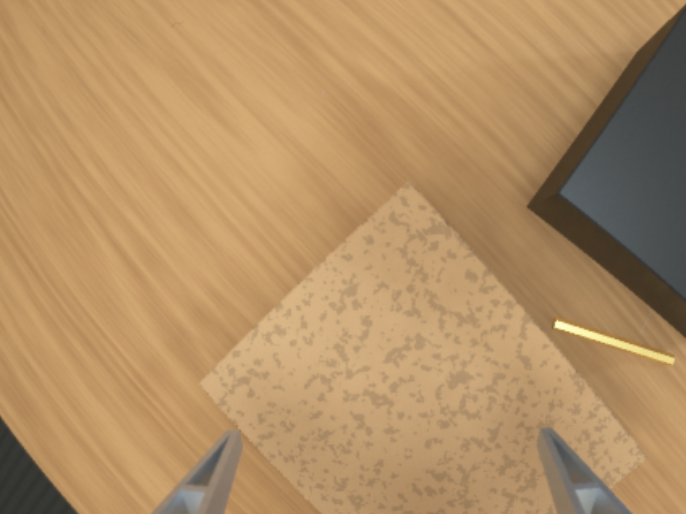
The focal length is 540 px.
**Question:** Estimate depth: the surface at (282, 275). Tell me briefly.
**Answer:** 0.255 m, roughly.

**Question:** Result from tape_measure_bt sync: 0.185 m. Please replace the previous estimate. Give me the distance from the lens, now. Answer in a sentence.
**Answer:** I'll go with the given 0.185 m.

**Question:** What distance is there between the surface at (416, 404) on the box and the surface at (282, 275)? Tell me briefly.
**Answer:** 0.064 m

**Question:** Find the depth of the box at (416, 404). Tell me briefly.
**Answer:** Depth: 0.156 m.

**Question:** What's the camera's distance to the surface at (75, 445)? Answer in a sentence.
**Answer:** It's 0.205 m away.

